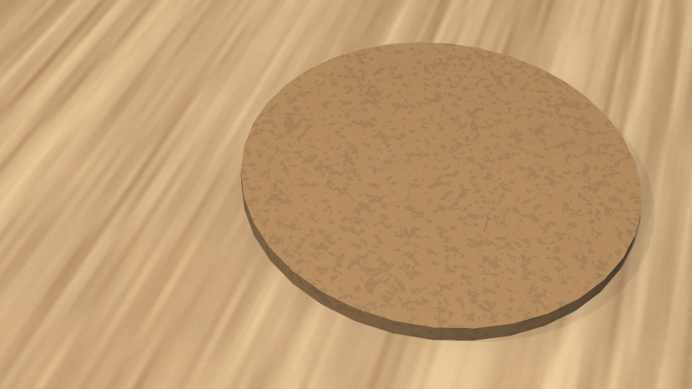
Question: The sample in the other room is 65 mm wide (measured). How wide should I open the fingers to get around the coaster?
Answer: approx. 89 mm

